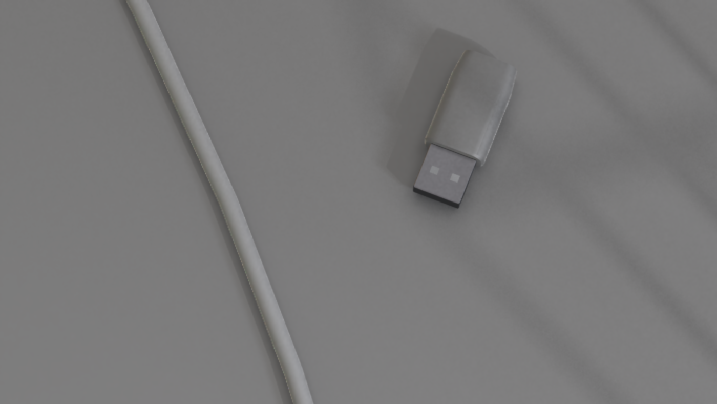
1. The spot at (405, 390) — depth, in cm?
roughly 58.7 cm
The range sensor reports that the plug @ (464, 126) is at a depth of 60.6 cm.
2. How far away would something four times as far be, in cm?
242.4 cm
